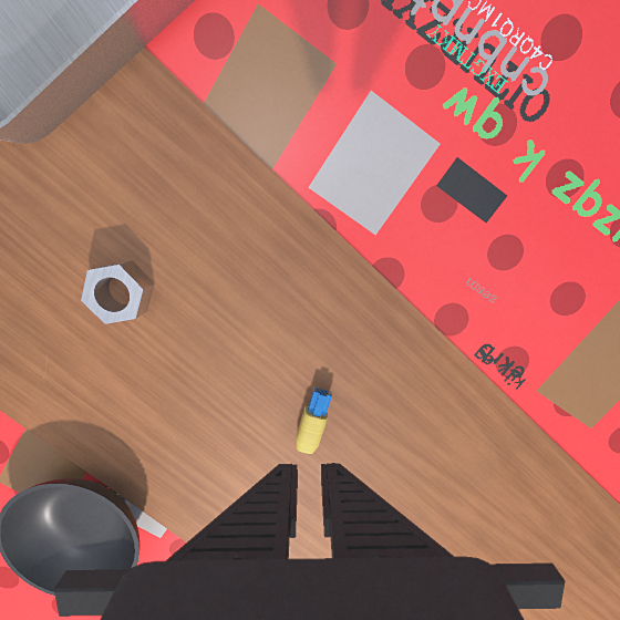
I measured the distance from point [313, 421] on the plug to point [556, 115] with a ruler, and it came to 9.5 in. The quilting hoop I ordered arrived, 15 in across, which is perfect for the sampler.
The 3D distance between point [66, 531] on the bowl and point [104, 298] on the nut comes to 7.8 in.
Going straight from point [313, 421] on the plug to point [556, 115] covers 9.5 in.
